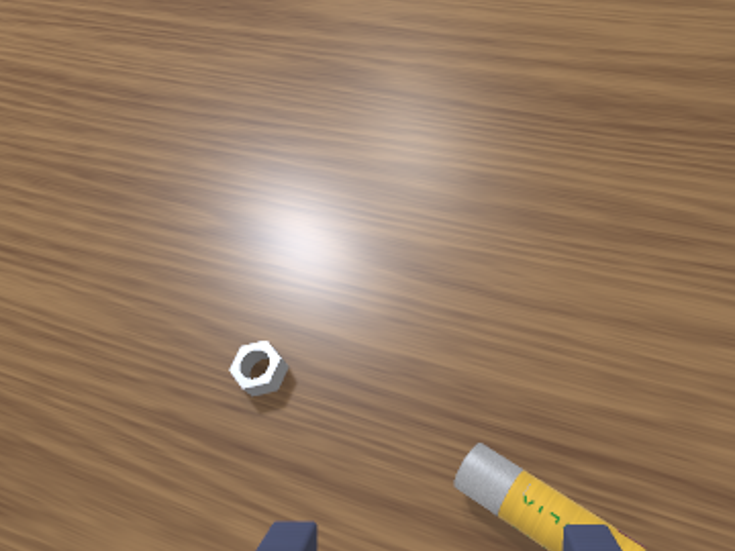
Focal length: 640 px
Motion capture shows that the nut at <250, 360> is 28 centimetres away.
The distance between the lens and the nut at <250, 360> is 28 centimetres.
